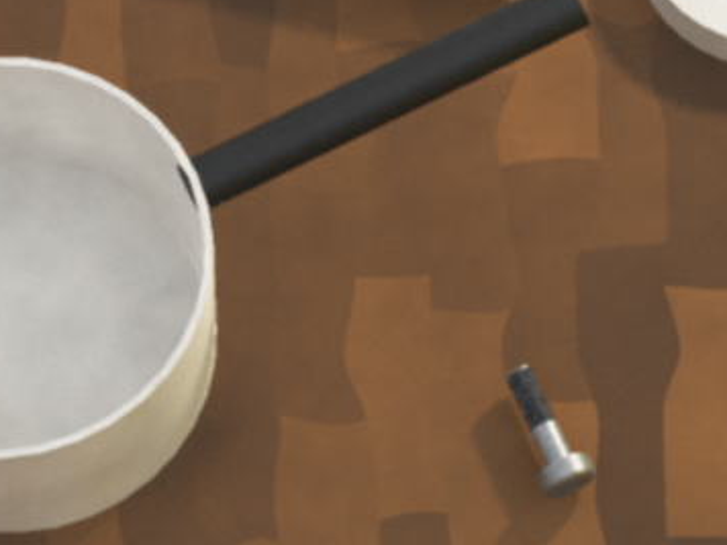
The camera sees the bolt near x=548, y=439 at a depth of 194 centimeters.
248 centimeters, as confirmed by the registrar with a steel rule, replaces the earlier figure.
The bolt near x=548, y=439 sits 248 centimeters from the camera.
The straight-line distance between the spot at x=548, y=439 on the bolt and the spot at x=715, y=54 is 25 centimeters.
